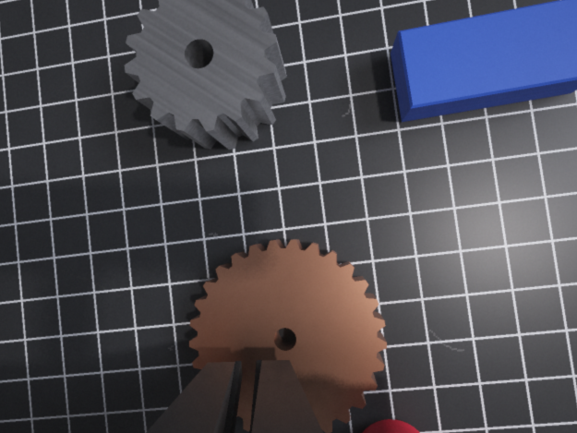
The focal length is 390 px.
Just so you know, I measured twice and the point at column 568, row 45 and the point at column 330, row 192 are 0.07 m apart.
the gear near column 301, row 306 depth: 0.11 m
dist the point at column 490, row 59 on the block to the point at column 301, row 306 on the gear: 0.08 m
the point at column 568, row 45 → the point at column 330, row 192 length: 0.07 m
